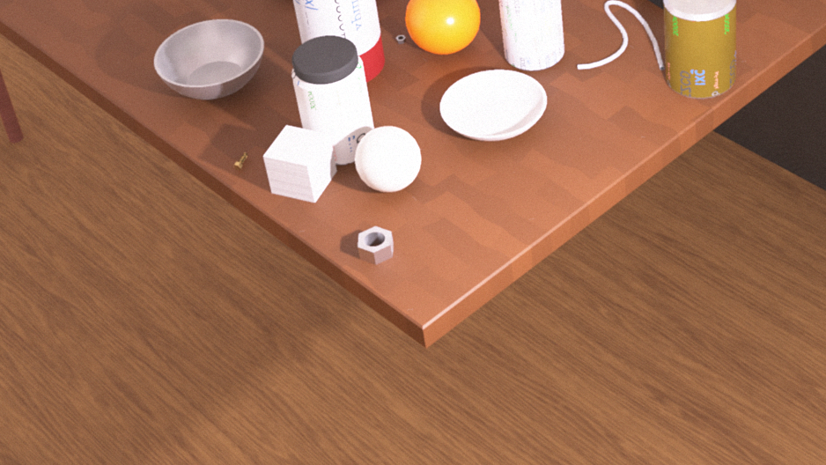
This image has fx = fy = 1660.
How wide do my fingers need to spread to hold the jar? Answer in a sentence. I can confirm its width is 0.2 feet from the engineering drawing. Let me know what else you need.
Edge to edge, the jar spans 0.2 feet.

